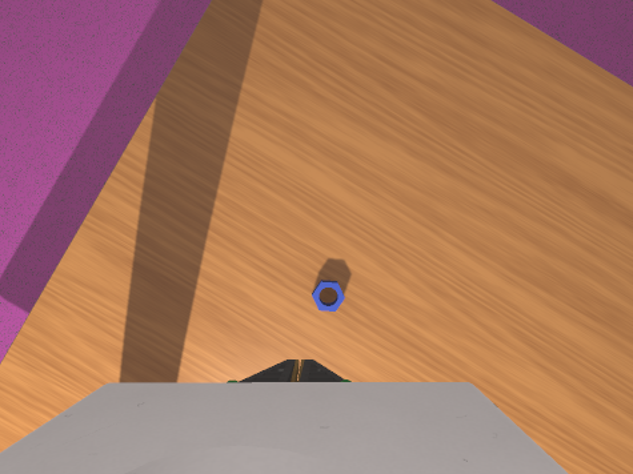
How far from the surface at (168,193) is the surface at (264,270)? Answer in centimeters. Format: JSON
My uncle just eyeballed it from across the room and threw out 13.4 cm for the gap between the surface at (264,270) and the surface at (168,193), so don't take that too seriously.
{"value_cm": 14.2}

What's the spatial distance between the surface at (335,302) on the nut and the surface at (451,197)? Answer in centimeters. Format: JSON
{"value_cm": 18}

